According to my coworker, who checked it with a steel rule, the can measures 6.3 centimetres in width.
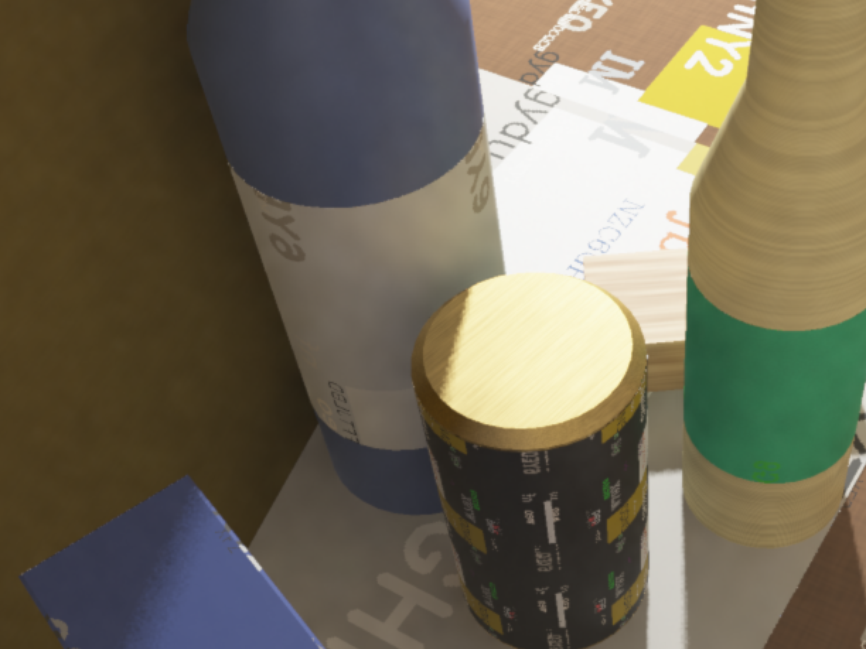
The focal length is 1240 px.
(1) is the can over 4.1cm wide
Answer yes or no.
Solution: yes
